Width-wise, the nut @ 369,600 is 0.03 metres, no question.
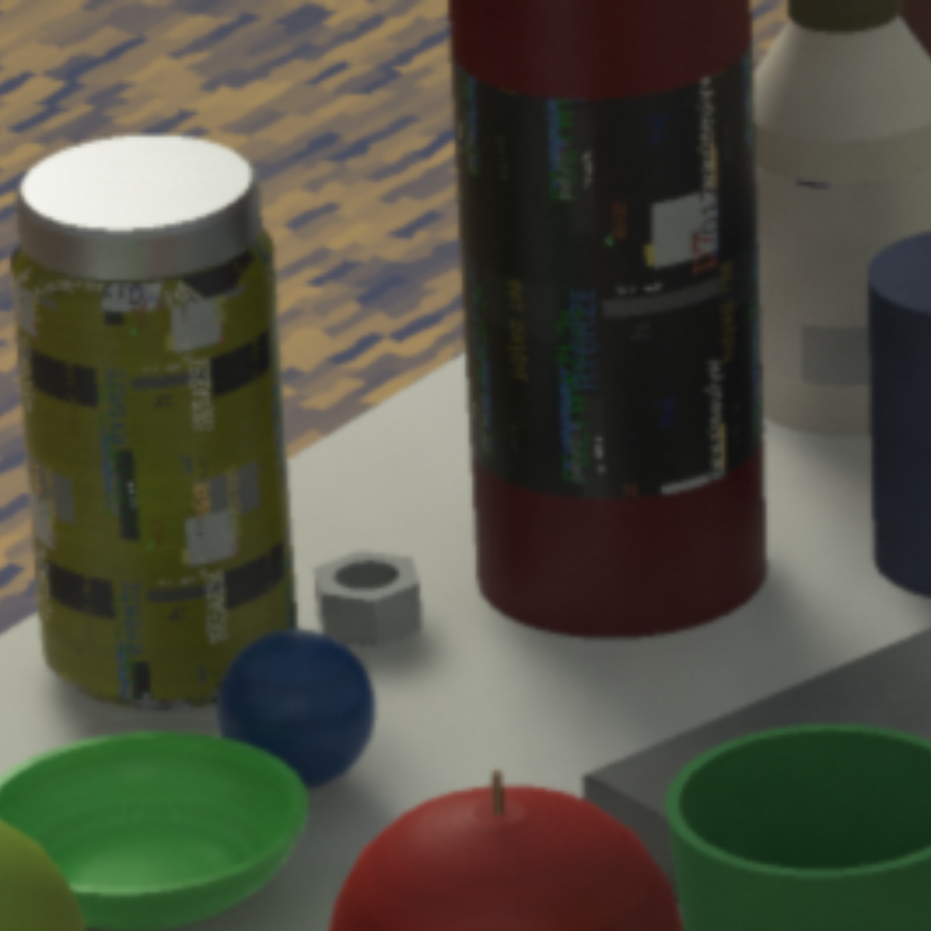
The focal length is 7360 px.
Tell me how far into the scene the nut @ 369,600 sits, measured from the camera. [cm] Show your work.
True span: about 3.0 cm (given)
Opposite edges: (316, 598), (418, 598)
Apparent span = 418 - 316 = 102 px
Distance from the camera = focal length * true span / apparent span = 7360 * 3.0 / 102 = 216.5 cm
